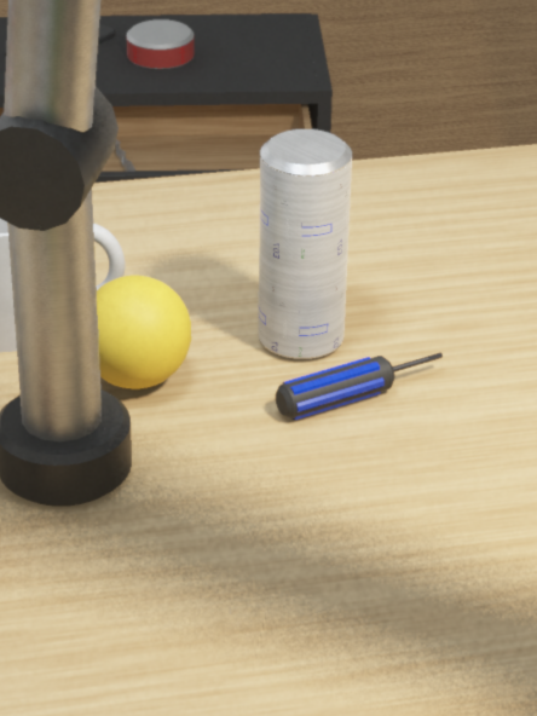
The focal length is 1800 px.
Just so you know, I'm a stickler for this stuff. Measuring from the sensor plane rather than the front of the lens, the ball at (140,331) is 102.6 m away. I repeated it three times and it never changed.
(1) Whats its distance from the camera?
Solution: Roughly 102.6 cm. The 102.6 m figure must have the wrong number or unit.
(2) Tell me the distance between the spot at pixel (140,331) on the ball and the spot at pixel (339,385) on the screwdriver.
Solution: Roughly 11.9 cm in a straight line.
